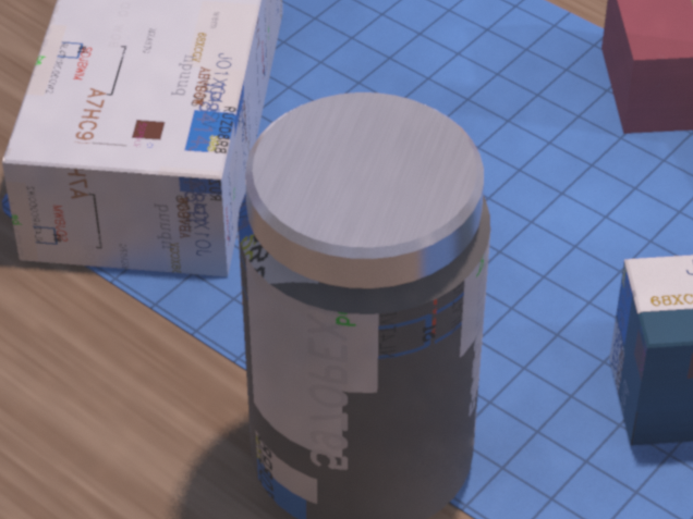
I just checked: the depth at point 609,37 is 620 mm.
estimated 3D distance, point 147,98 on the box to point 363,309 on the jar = 151 mm.
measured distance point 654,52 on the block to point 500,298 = 95 mm.
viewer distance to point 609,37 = 620 mm.
